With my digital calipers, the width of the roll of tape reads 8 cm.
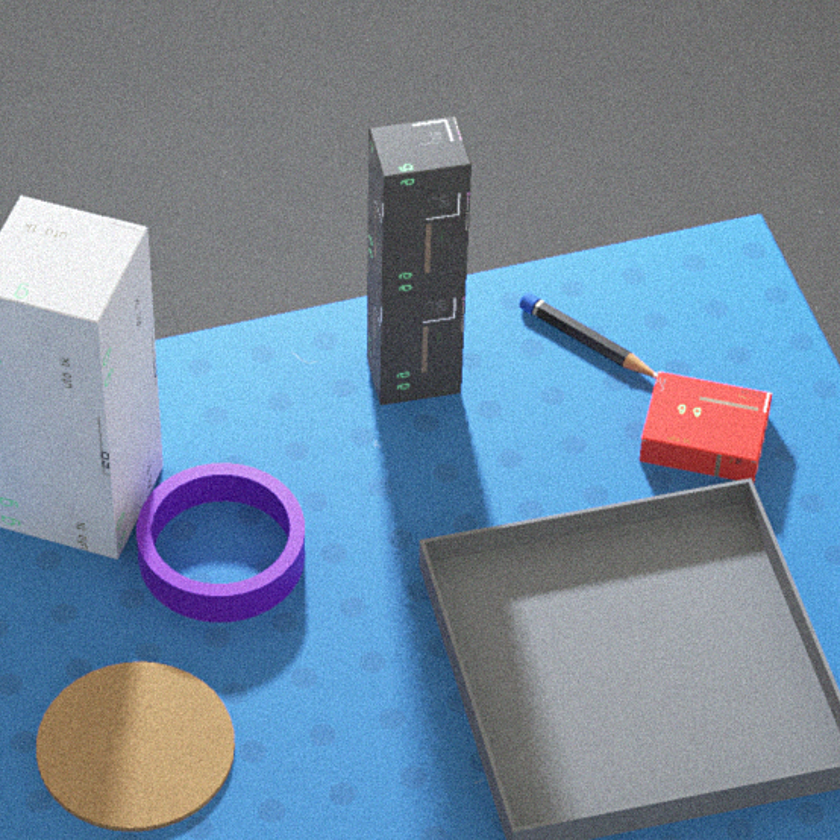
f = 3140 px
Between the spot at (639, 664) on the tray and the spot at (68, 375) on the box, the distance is 30 cm.
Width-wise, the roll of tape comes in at 8 cm.
